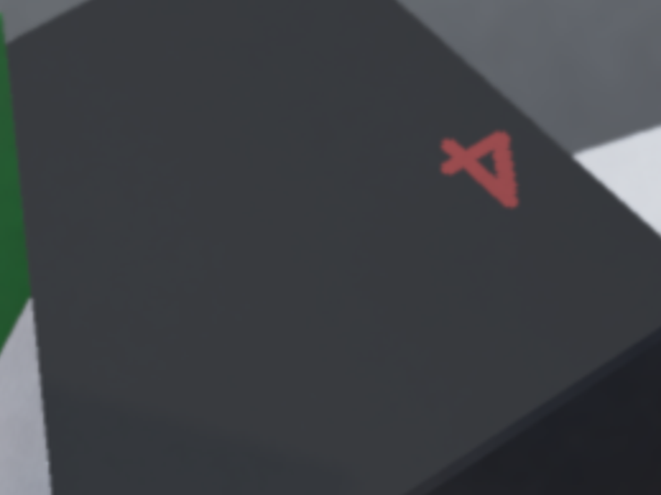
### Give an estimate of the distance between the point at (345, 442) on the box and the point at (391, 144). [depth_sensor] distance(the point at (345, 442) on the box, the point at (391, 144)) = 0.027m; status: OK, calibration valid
0.027m.

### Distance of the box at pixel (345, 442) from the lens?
0.197m.

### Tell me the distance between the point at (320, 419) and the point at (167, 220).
0.02m.

